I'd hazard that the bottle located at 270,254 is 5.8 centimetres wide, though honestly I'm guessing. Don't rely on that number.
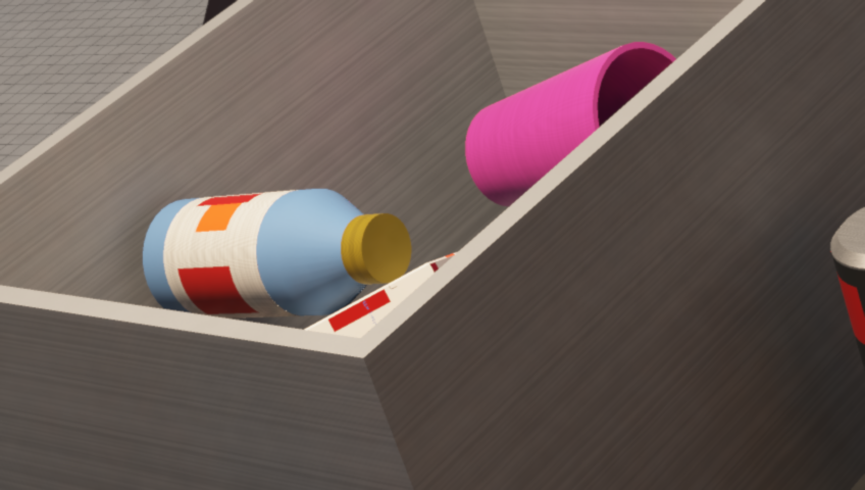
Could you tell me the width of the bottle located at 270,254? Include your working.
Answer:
Depth ≈ 113.3 cm
Endpoints: (274, 191), (279, 316)
Span in pixels = √((279 − 274)² + (316 − 191)²) = 125 px
Focal length ≈ 2580 px
True span = depth × span in pixels ÷ focal length = 113.3 × 125 ÷ 2580 = 5.5 cm
